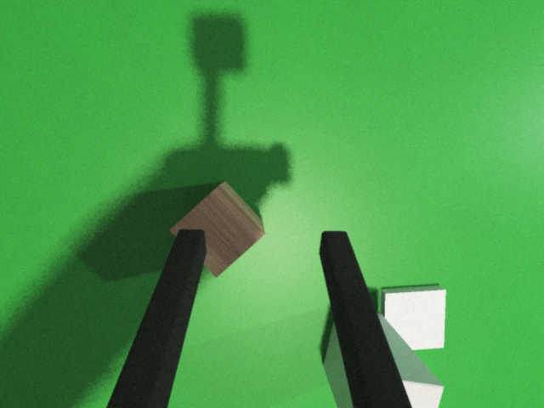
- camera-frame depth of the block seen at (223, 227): 21.5 cm
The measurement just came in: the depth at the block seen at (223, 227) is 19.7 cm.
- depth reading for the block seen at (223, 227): 19.7 cm
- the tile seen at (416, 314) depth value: 25.1 cm
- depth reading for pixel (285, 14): 22.3 cm
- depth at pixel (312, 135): 23.6 cm
